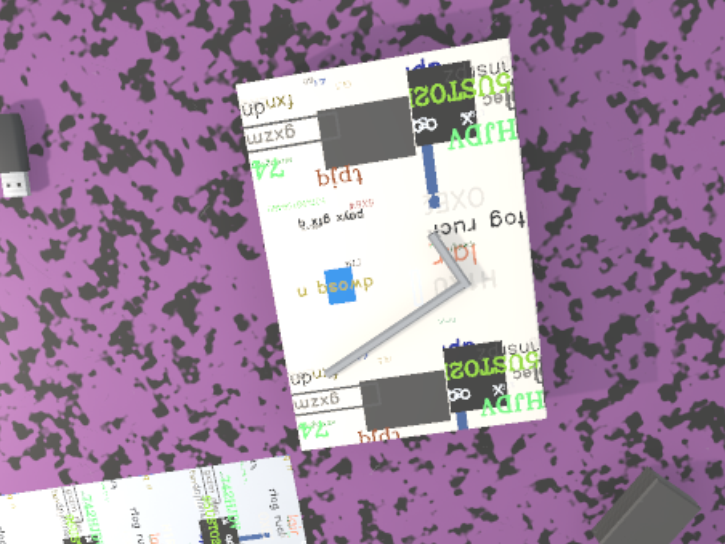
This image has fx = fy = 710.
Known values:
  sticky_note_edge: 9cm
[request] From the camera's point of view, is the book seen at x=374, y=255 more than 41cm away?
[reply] no
